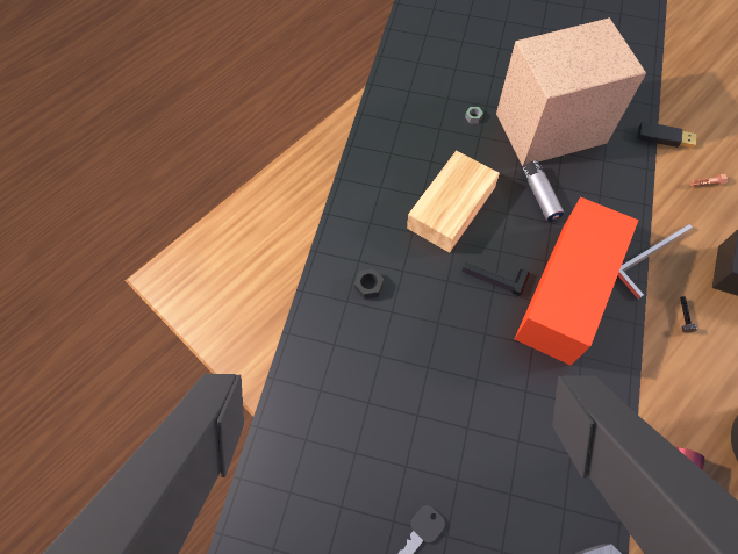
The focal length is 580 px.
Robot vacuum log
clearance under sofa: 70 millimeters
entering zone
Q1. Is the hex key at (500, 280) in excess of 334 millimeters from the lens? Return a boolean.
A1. True

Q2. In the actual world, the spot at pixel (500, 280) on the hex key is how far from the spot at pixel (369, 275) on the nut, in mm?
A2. Close to 98 millimeters.

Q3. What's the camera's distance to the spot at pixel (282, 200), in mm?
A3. The depth is 478 millimeters.

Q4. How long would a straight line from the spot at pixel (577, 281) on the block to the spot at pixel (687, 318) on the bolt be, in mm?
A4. Roughly 97 millimeters in a straight line.

